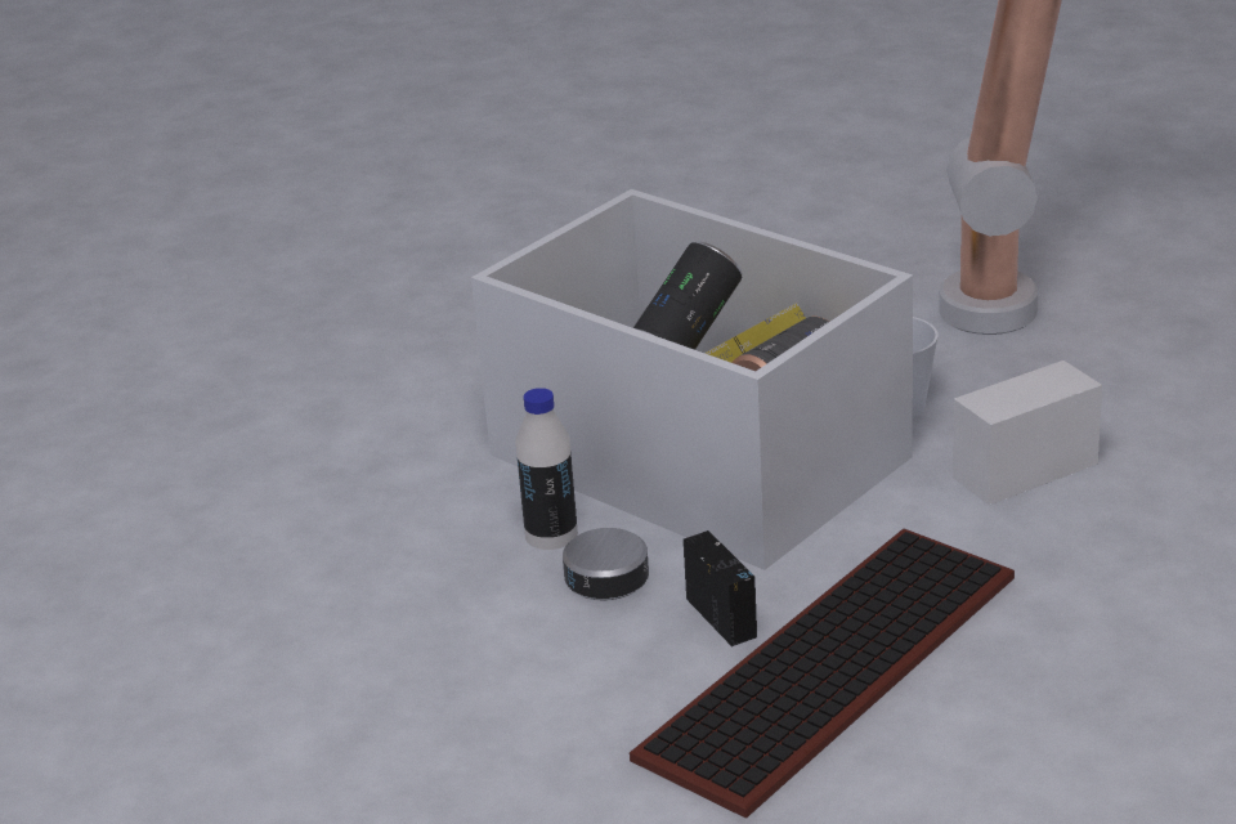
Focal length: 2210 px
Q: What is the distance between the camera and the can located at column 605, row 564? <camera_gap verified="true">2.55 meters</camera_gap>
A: 2.55 meters
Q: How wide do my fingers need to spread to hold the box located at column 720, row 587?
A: 0.12 meters
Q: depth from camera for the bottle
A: 2.6 meters
